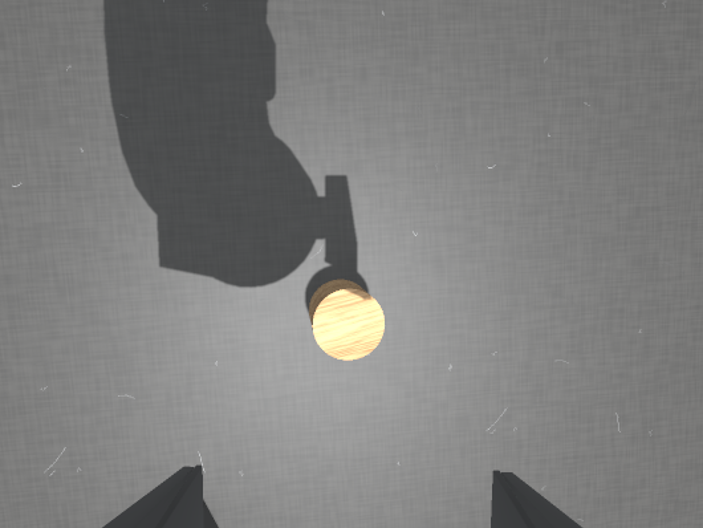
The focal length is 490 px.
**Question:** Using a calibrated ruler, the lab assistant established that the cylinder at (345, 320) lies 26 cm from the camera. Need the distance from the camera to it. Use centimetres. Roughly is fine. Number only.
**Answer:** 26

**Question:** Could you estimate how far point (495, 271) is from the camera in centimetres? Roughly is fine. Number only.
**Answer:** 32

